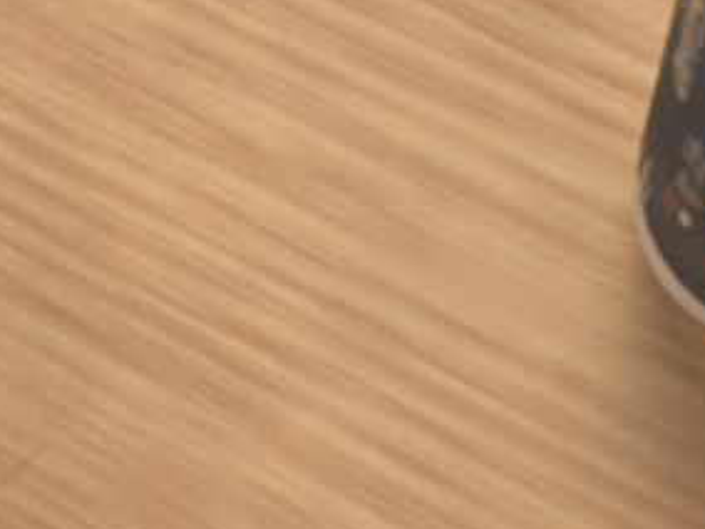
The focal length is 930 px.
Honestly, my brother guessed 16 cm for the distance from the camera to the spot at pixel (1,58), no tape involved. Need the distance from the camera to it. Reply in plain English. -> The z-distance from the camera to the spot at pixel (1,58) is 20 cm.
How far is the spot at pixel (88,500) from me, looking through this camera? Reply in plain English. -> The camera sees the spot at pixel (88,500) at a depth of 18 cm.
